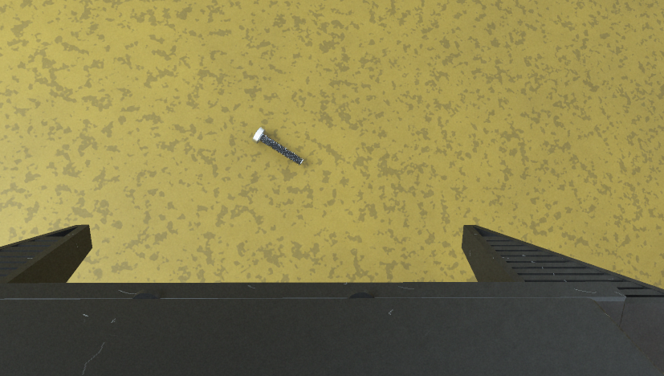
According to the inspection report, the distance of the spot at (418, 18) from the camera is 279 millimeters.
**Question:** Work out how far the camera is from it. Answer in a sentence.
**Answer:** That's 279 millimeters.

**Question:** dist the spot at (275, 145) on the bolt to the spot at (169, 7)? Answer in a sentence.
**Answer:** I get 87 millimeters.

